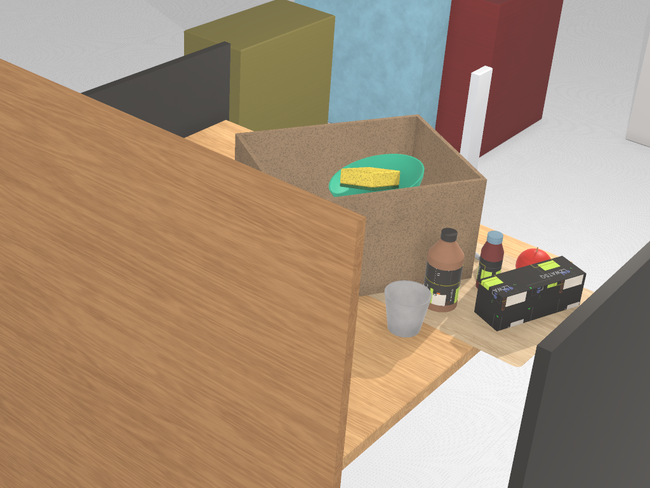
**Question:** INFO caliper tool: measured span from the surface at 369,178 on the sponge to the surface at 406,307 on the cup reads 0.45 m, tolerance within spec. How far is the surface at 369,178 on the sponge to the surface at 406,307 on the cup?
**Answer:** 0.45 m.

